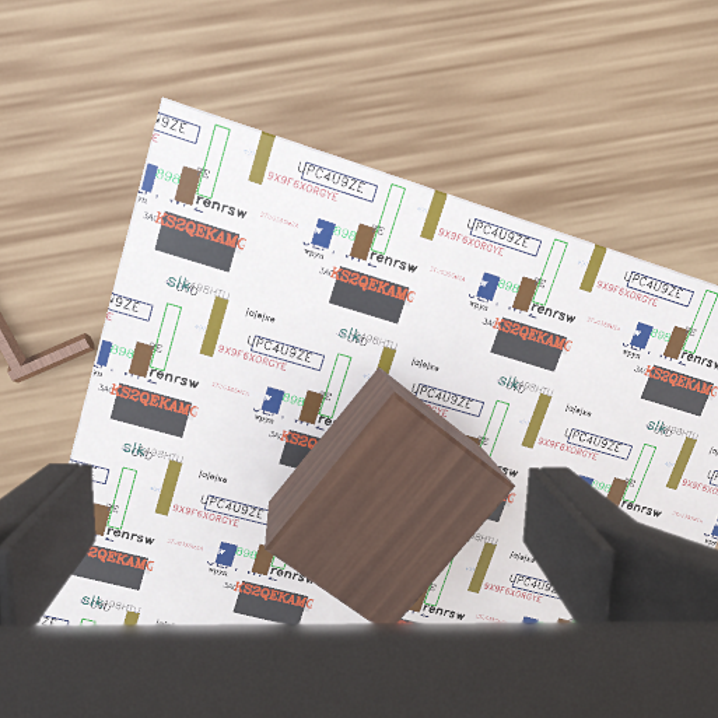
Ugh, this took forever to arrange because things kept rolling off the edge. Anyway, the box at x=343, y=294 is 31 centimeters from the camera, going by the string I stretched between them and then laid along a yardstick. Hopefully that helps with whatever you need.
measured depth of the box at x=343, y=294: 31 centimeters
